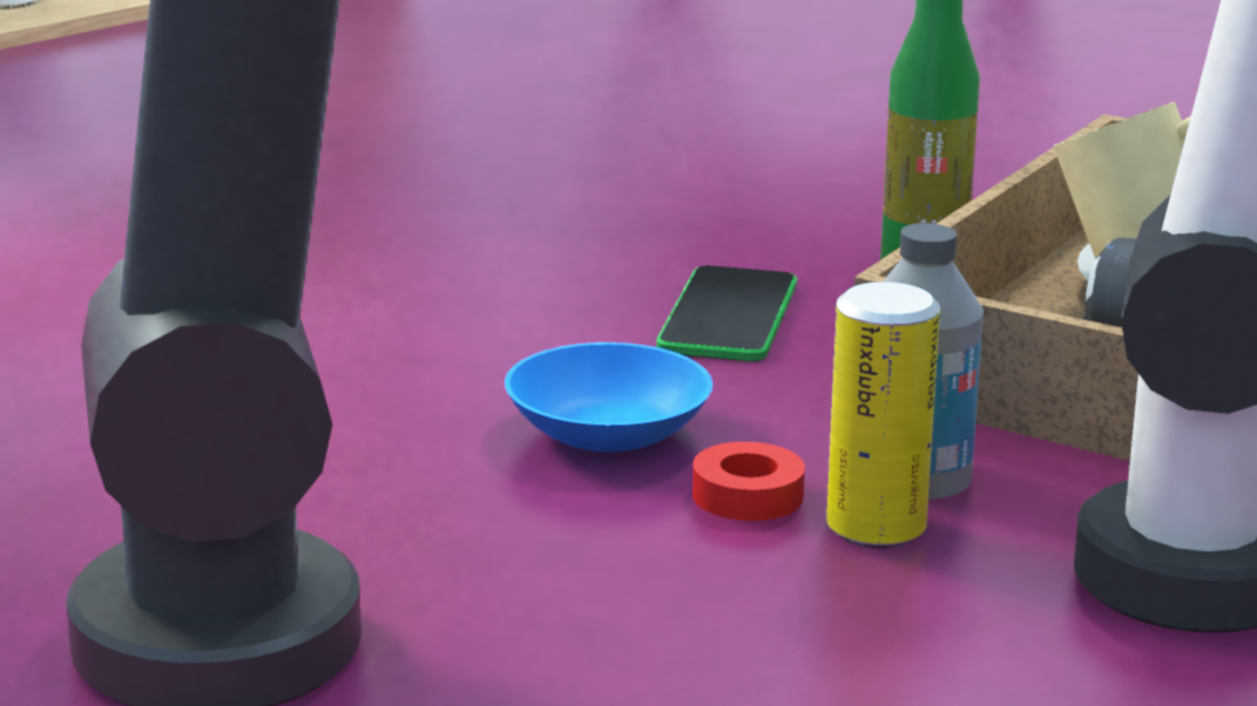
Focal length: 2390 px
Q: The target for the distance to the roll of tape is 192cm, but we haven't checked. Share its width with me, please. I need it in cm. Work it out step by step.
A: Depth ≈ 130.5 cm
Edge pixels: (693, 481), (803, 481)
Apparent span = 803 − 693 = 110 px
True span = depth × apparent span ÷ focal length = 130.5 × 110 ÷ 2390 = 6.0 cm
